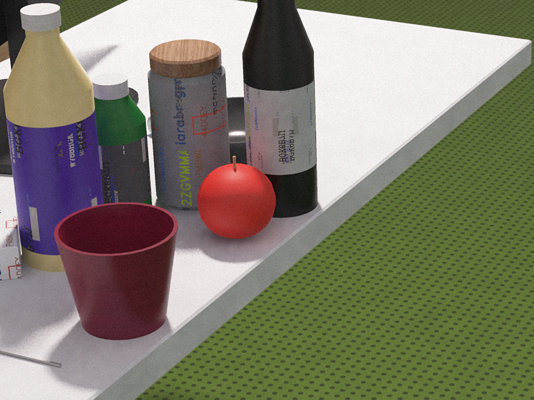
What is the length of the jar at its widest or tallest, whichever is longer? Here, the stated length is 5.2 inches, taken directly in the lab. 5.2 inches
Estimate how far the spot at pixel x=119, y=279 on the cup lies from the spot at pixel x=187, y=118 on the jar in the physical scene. 8.2 inches
